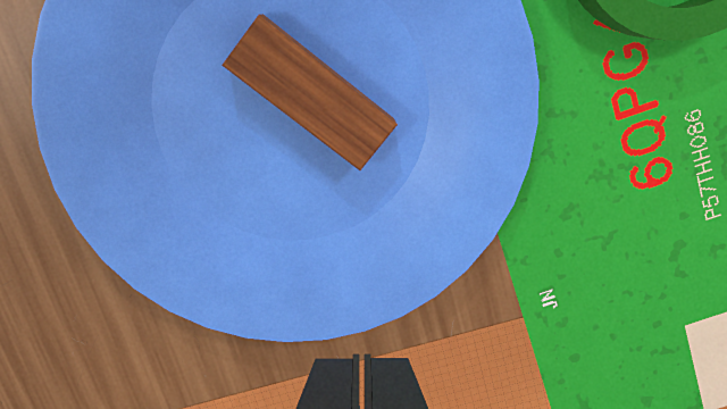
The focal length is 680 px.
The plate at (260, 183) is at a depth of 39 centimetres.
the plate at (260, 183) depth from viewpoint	39 centimetres
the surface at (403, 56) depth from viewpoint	37.4 centimetres
